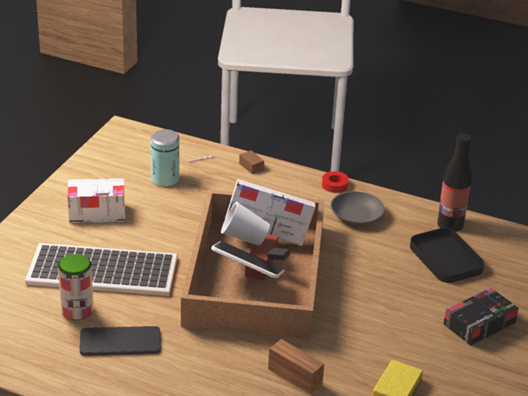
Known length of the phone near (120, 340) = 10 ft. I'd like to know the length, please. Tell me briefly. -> I think there's been a mix-up: it looks like 0.5 ft, not 10 ft.
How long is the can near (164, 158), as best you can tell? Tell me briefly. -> Roughly 0.4 ft.
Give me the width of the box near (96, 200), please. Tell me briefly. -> Looks like 0.4 ft.
